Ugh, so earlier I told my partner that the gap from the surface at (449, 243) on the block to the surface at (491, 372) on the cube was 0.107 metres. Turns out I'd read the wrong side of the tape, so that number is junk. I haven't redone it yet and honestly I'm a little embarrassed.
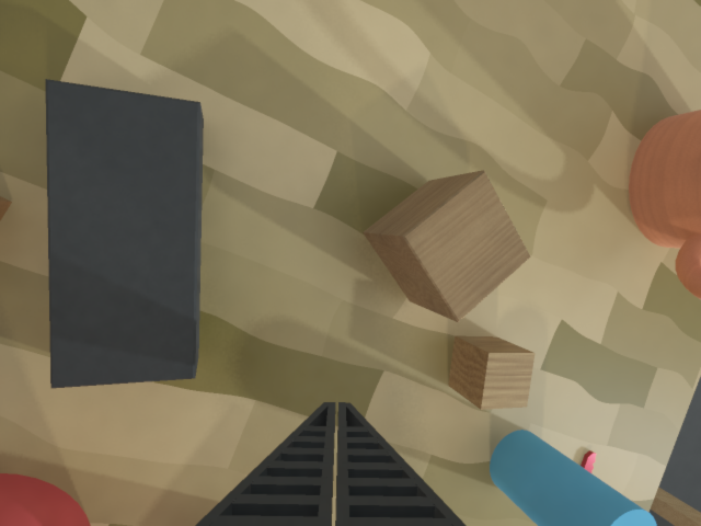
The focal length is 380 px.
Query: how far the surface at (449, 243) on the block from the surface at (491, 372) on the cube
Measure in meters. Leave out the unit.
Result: 0.065
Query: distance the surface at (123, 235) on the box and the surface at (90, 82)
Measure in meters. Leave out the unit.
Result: 0.056
